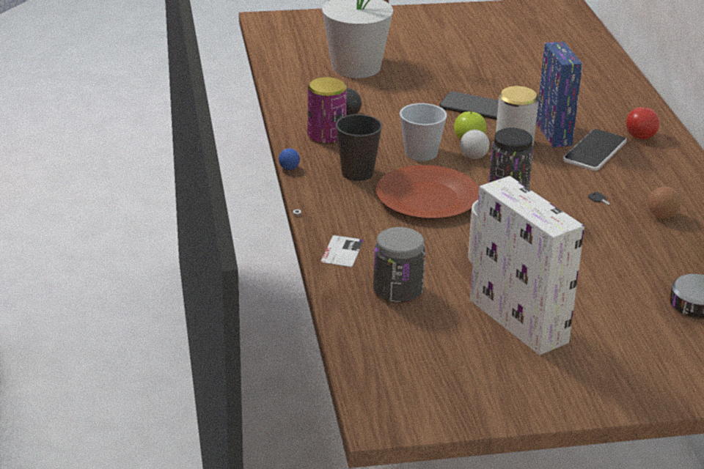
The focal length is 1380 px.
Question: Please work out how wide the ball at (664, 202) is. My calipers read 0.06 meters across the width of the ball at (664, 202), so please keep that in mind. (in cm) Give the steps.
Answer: True span ≈ 6.0 cm (from the question)
No estimate is needed, so the answer is 6.0 cm.
